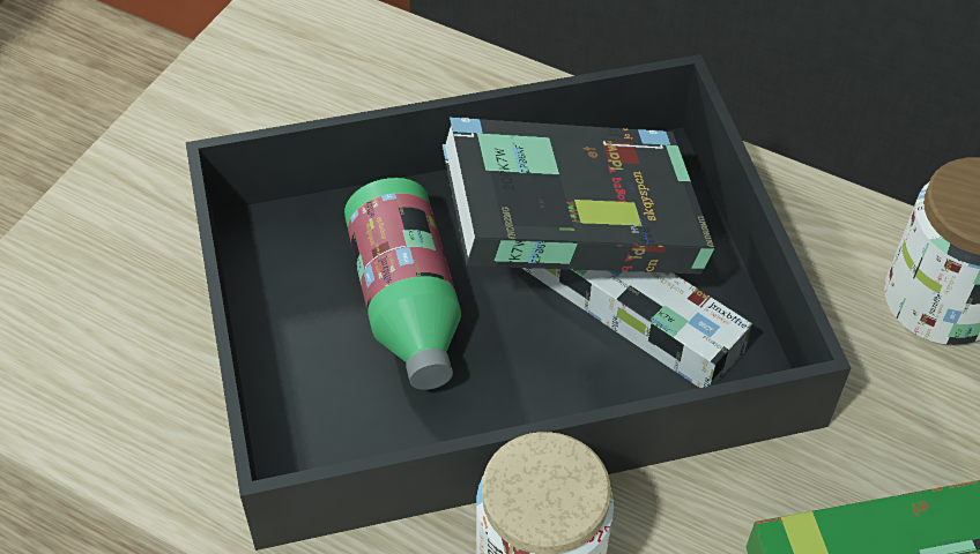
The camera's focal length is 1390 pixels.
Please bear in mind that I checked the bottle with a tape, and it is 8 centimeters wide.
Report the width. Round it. 8 centimeters
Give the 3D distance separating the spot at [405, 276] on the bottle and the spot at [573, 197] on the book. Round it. 16 centimeters
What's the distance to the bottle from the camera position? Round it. 122 centimeters
